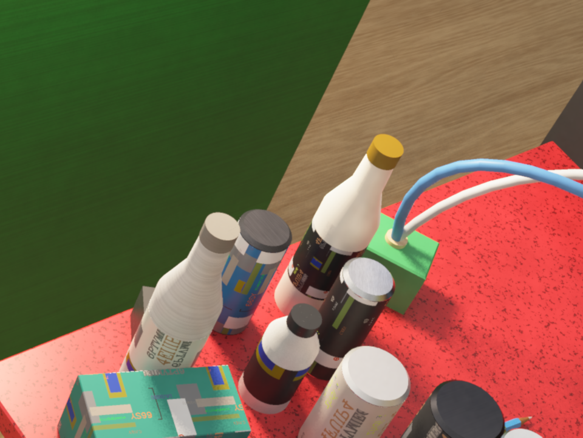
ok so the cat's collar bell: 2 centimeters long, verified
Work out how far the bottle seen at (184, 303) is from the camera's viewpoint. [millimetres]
1187
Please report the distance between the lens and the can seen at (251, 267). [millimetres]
1314
